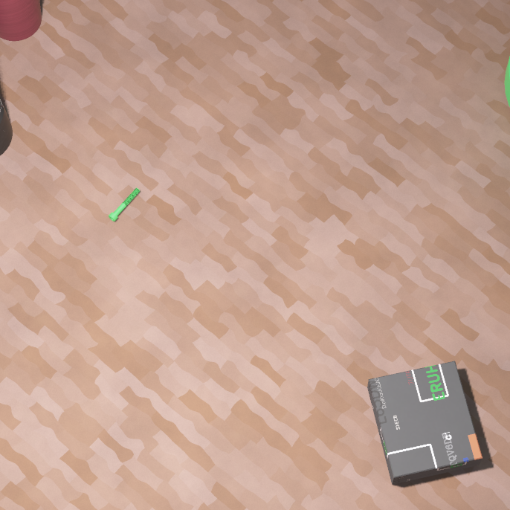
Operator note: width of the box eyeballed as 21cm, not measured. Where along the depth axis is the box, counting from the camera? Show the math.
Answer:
True span: about 7.8 cm
Edge pixels: (379, 433), (469, 410)
Span in pixels = sqrt((469 - 379)^2 + (433 - 410)^2) = 93 px
Focal length: about 1320 px
Depth = focal length * true span / span in pixels = 1320 * 7.8 / 93 = 110.7 cm
